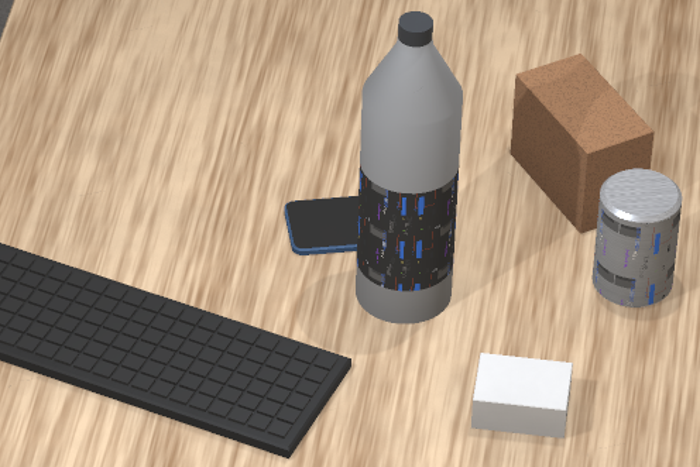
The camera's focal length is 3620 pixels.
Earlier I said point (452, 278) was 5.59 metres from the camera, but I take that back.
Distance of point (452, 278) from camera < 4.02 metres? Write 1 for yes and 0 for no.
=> 1
